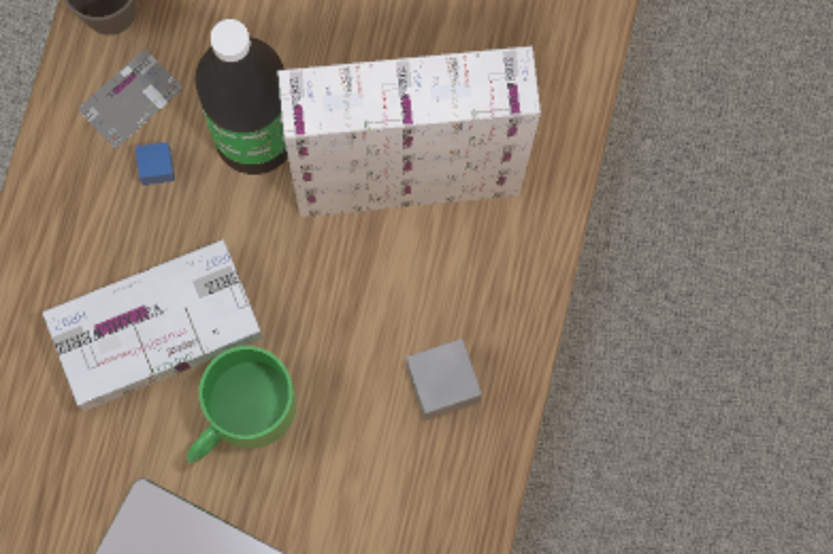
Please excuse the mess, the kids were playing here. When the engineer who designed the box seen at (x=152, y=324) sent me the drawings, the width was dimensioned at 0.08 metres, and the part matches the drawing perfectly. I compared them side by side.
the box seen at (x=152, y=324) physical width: 0.08 metres
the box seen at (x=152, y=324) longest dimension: 0.15 metres
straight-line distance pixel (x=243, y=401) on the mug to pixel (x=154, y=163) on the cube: 0.2 metres
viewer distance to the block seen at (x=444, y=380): 1.52 metres
